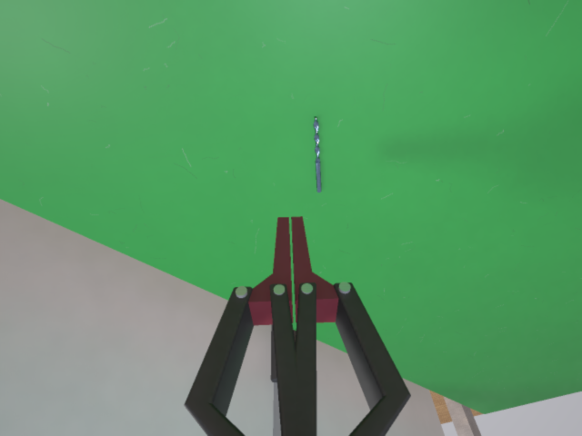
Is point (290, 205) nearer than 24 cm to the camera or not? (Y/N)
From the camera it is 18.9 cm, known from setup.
Y
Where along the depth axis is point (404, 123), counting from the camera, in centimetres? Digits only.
15.5
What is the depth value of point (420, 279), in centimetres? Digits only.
24.9
